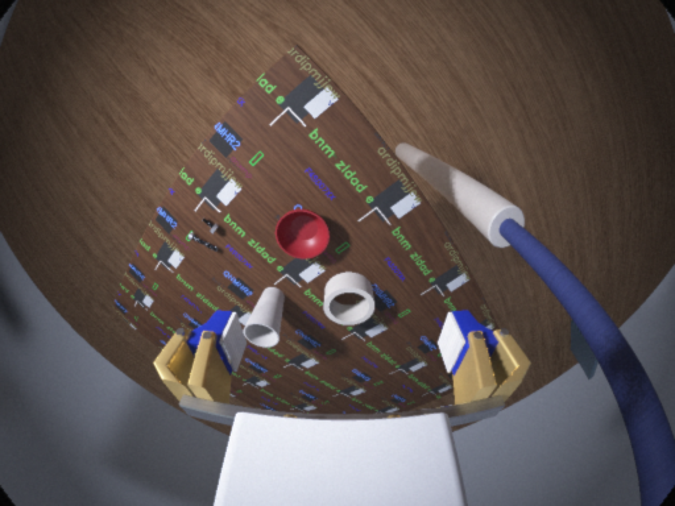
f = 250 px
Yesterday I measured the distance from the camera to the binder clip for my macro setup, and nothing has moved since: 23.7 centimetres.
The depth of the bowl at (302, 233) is 44.6 centimetres.
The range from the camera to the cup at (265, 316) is 43 centimetres.
